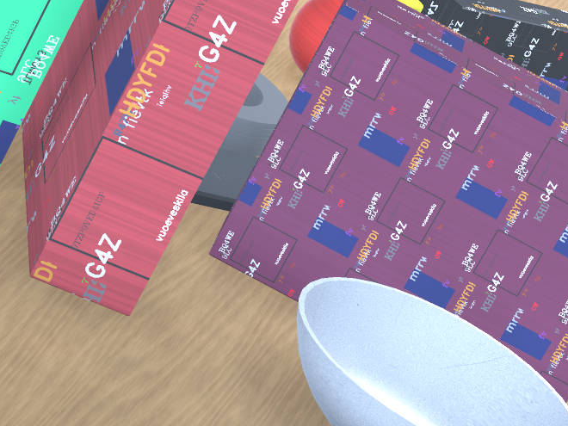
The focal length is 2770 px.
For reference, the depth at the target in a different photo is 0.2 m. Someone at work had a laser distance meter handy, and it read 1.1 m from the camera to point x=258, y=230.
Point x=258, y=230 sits 1.1 m from the camera.
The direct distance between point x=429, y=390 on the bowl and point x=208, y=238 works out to 0.12 m.
